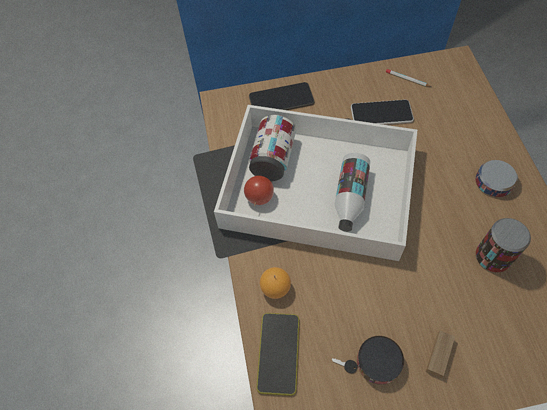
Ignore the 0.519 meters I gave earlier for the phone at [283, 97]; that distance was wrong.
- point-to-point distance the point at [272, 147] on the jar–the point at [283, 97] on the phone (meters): 0.236
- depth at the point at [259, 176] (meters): 1.138
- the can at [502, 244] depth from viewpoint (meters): 0.987
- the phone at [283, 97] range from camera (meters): 1.326
